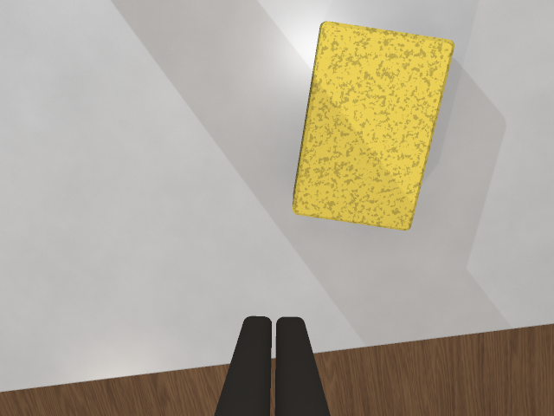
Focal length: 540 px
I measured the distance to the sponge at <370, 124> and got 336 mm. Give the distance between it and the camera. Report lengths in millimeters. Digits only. 336
